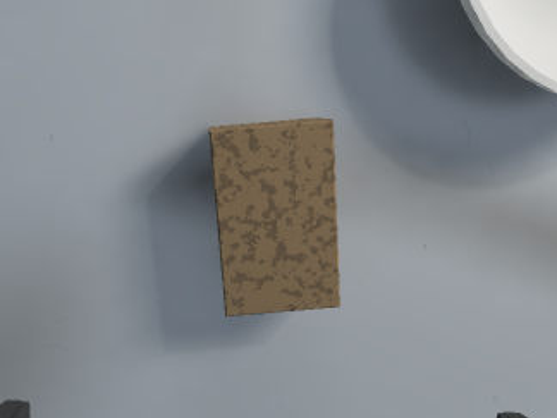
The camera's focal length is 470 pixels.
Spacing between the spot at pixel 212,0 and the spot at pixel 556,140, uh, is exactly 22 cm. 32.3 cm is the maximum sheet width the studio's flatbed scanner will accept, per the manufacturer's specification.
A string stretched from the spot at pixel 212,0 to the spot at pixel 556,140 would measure 22 cm.
